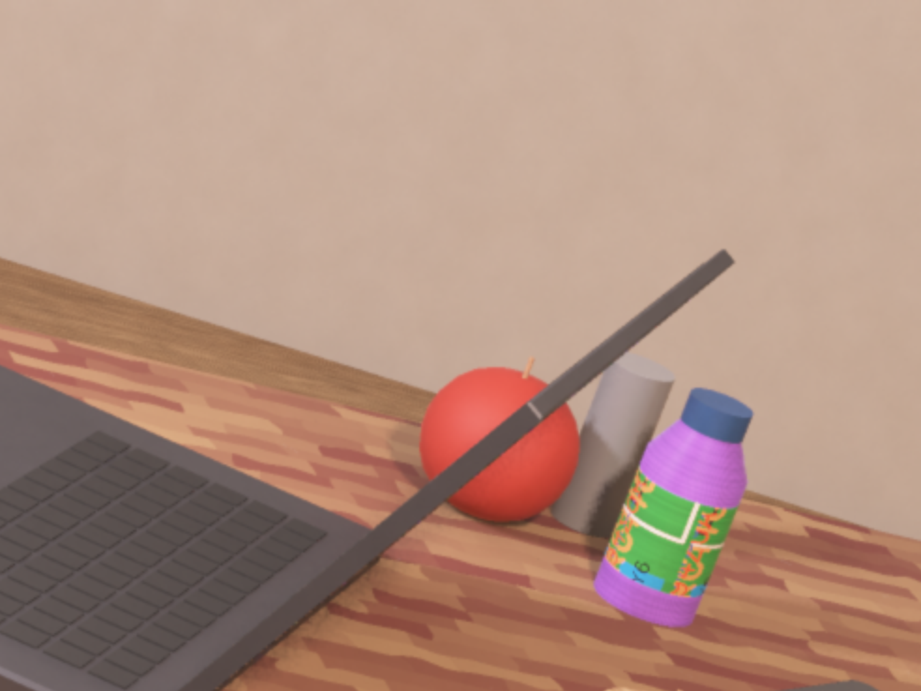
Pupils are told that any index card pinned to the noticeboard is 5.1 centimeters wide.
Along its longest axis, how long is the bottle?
11 centimeters
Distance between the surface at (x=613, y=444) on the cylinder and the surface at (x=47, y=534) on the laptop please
37 centimeters
